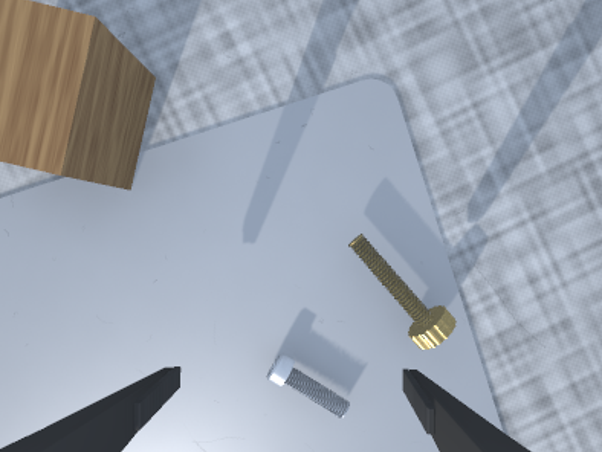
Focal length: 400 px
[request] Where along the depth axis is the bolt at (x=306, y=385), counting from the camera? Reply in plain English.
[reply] It's roughly 16.3 centimeters from the lens.
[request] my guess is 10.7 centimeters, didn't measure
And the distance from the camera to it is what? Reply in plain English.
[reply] The camera is 16.3 centimeters from the bolt at (x=306, y=385).
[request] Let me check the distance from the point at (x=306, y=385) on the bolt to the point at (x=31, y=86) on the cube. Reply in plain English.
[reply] About 14.3 centimeters.
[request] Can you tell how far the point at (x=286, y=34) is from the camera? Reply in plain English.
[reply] About 17.5 centimeters.
